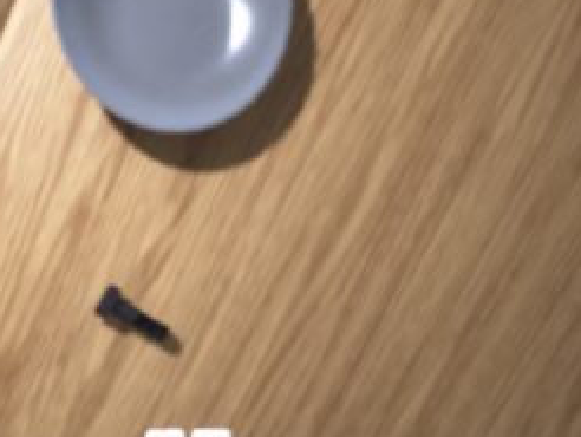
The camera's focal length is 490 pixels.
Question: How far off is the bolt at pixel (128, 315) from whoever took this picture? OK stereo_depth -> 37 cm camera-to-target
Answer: 37 cm.

